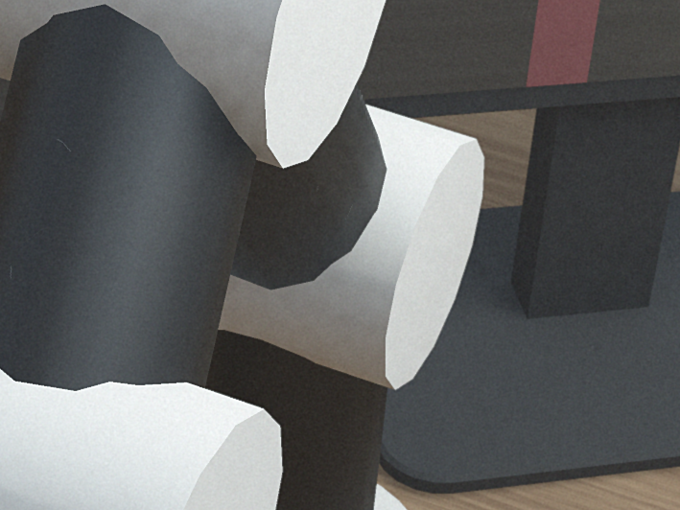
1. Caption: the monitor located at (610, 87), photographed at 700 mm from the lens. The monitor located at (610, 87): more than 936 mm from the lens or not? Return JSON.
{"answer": false}
